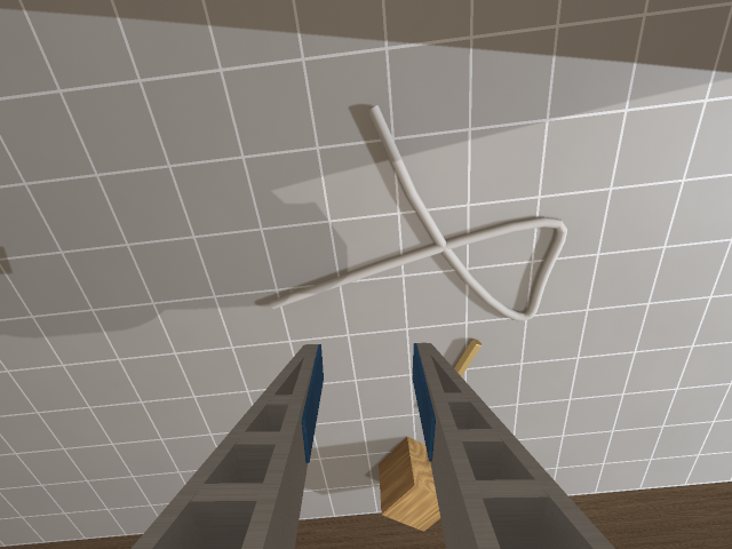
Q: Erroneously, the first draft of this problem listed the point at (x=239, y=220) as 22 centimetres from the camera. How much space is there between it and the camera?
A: Approximately 19.3 centimetres.
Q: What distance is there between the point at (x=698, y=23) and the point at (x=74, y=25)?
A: Approximately 28.7 centimetres.
